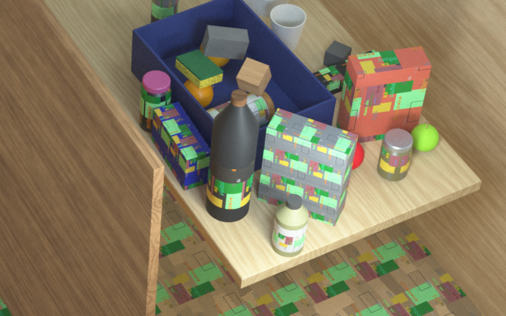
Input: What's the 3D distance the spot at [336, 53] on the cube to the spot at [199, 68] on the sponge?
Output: about 0.33 m
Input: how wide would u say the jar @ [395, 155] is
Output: about 0.06 m
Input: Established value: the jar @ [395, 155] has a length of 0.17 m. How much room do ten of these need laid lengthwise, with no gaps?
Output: 1.7 m
